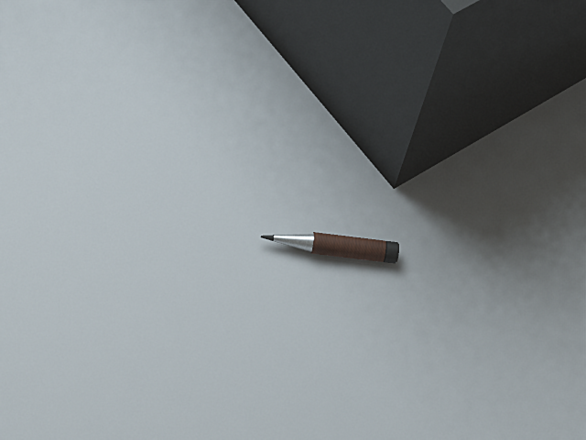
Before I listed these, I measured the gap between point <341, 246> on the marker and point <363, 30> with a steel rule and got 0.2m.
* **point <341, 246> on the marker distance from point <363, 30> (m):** 0.2
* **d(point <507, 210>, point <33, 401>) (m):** 0.49
